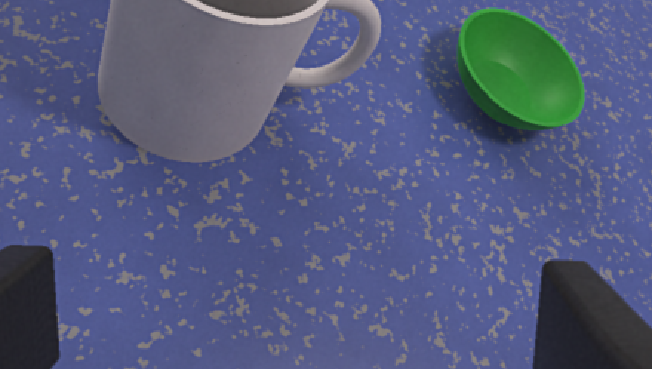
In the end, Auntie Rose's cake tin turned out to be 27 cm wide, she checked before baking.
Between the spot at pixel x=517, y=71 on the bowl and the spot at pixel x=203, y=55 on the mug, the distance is 25 cm.
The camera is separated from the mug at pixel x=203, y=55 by 25 cm.
